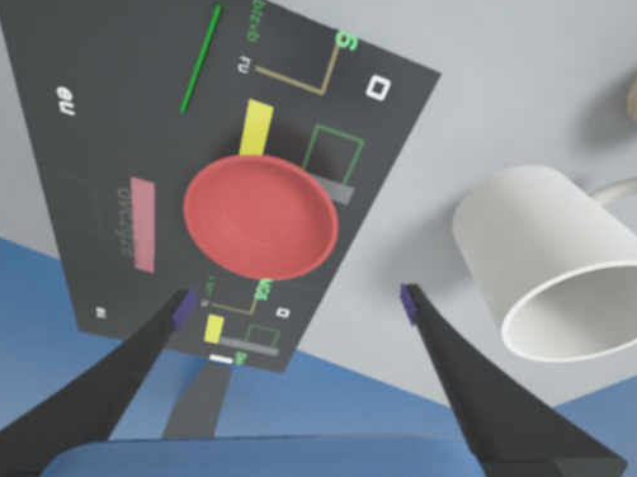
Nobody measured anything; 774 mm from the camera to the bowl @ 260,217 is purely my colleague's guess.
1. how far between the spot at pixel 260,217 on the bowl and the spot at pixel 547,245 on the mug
170 mm
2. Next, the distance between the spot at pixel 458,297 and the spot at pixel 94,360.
2493 mm
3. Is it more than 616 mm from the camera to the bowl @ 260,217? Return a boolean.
False
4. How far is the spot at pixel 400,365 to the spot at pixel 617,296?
221 mm
